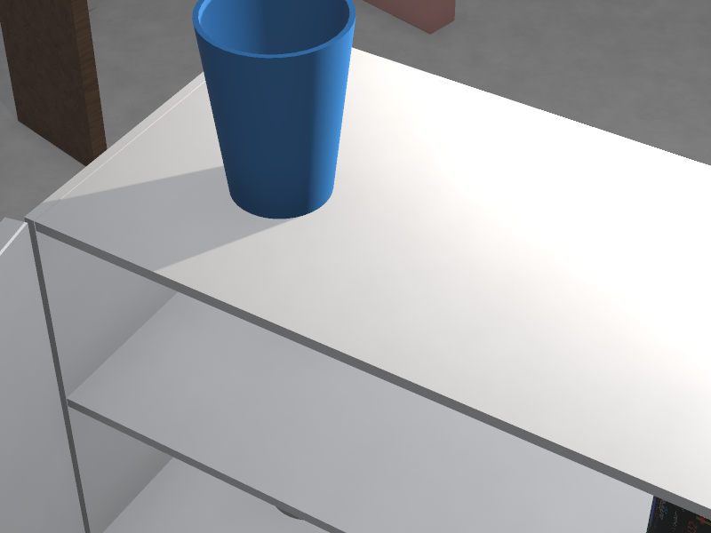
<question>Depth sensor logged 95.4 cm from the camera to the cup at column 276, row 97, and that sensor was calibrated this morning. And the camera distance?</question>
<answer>95.4 cm</answer>
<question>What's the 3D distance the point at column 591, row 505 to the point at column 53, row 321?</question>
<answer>41.1 cm</answer>
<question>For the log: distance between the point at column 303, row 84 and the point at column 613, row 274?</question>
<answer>24 cm</answer>
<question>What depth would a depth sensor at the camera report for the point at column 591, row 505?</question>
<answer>106.8 cm</answer>
